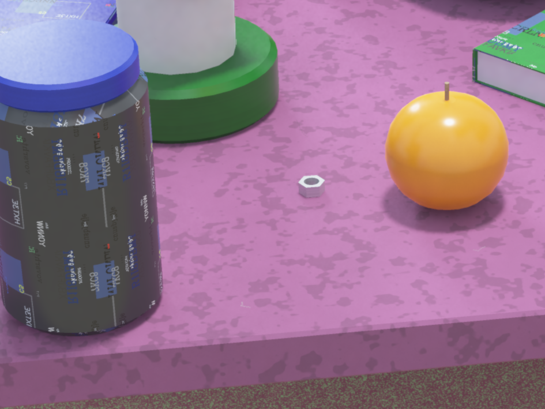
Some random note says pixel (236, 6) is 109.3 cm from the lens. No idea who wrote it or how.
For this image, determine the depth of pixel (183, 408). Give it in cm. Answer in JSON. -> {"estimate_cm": 238.7}
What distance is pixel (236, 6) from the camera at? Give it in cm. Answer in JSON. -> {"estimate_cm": 142.6}
